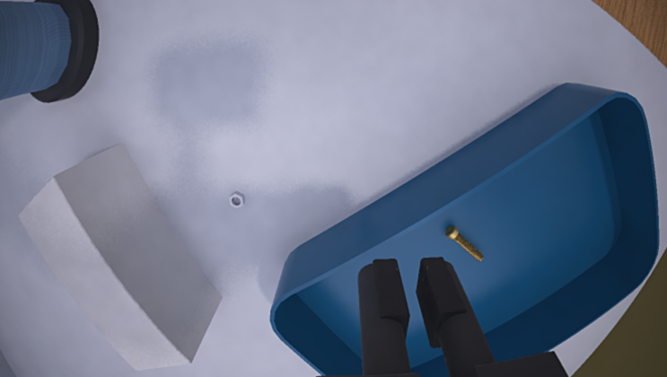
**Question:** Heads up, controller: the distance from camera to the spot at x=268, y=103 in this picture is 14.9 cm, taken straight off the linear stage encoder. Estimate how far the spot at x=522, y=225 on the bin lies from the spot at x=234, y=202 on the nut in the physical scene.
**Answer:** 16 cm.

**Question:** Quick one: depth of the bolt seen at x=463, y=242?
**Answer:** 16.3 cm.

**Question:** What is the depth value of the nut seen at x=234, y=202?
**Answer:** 16.7 cm.

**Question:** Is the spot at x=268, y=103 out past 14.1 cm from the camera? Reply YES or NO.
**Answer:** YES.

